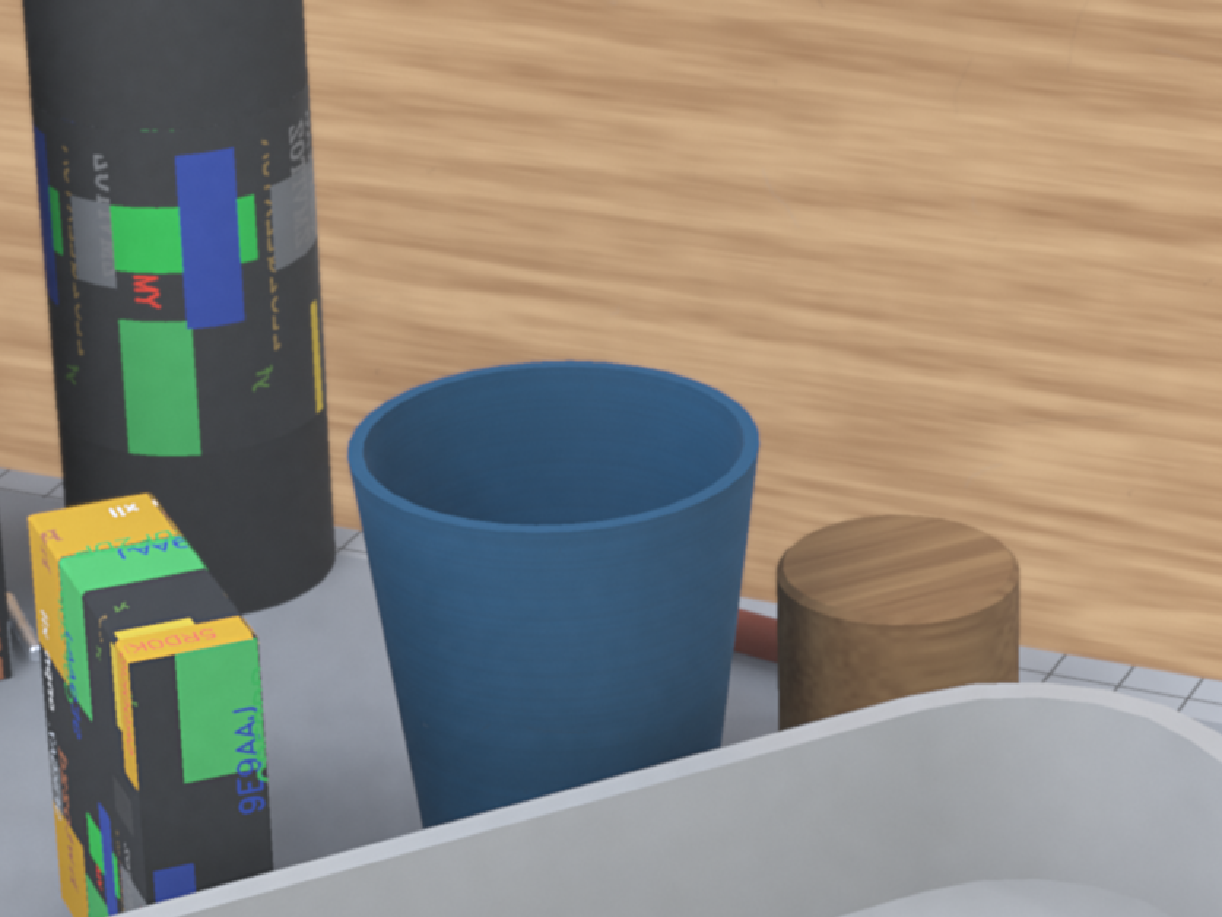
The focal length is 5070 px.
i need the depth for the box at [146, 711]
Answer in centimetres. 91.8 cm.
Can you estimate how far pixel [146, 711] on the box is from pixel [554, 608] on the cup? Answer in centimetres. 8.3 cm.
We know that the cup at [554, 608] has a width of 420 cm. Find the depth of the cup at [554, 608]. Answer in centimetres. 95.1 cm.
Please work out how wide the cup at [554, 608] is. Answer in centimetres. 420 cm can't be right. It looks like about 7.2 cm.
